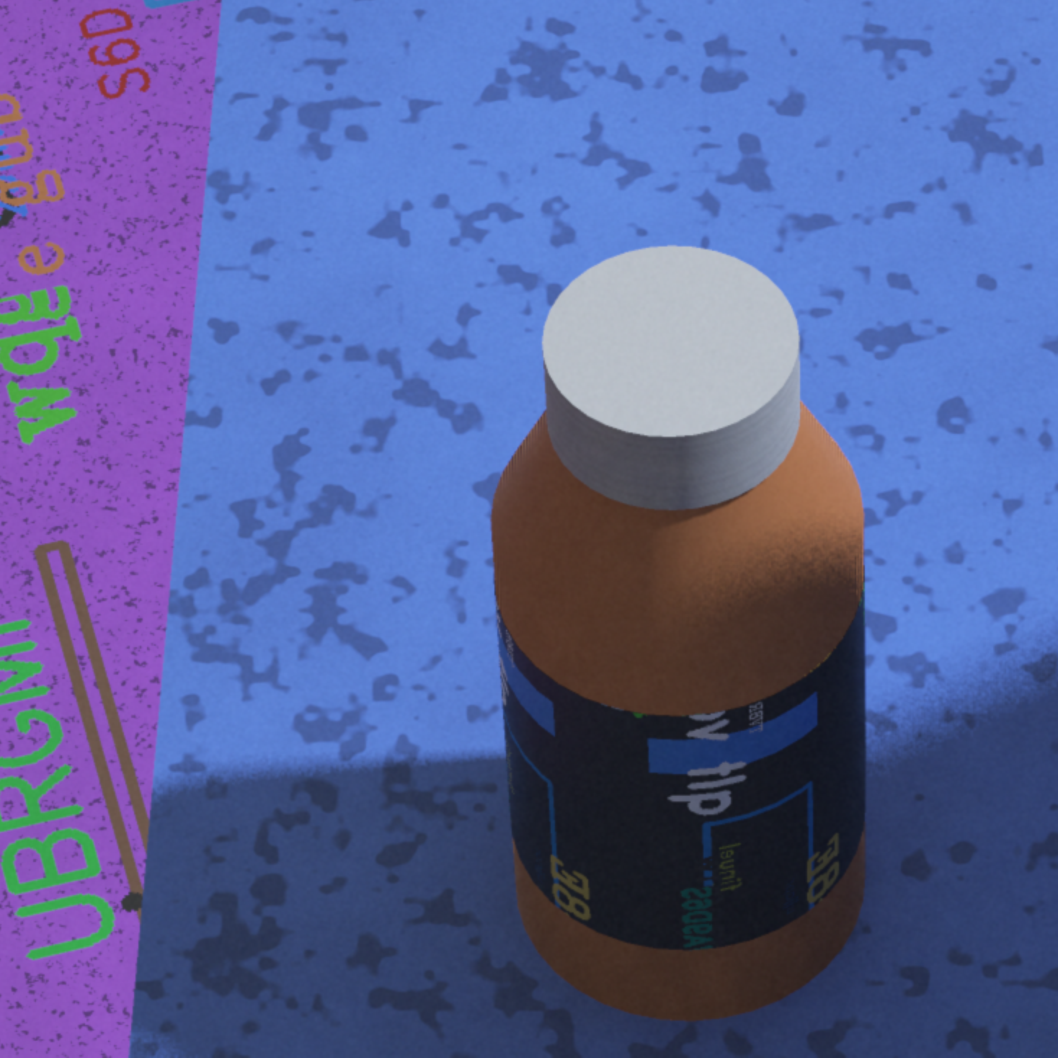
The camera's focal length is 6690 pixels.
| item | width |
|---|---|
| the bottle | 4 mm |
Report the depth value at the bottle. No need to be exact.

79 centimeters

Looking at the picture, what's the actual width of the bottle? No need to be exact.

Roughly 4 centimeters. The 4 mm figure must have the wrong number or unit.

